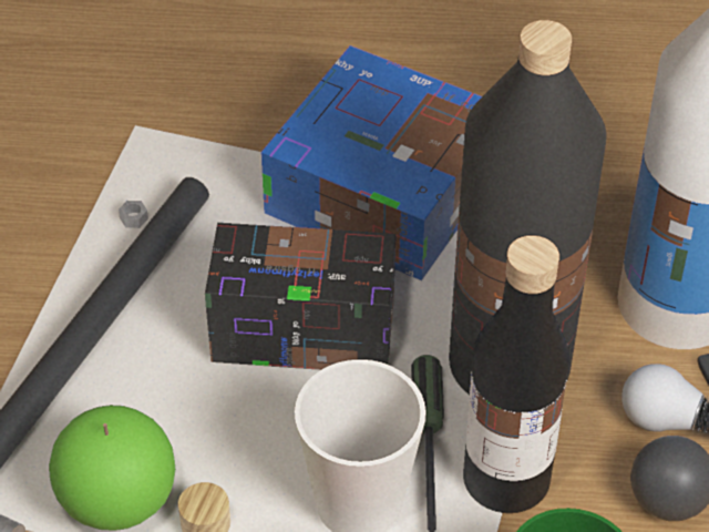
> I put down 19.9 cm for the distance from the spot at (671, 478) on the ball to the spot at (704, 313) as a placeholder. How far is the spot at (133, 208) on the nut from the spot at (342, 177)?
17.5 cm.
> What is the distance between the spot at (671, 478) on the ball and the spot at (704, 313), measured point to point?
15.3 cm.
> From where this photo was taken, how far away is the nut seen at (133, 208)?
140.2 cm.
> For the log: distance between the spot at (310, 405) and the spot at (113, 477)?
13.4 cm.
